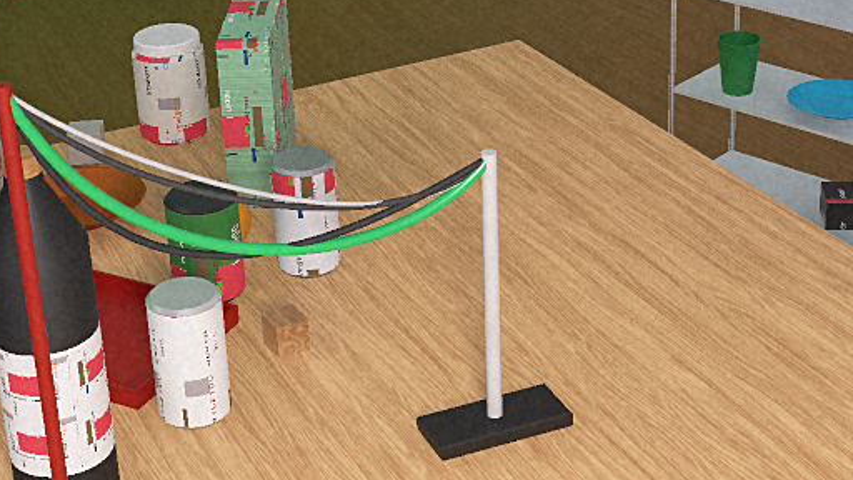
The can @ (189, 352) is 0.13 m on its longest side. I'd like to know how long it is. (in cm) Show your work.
Real span ≈ 13.0 cm, as given
There's nothing to calculate: the length is 13.0 cm.
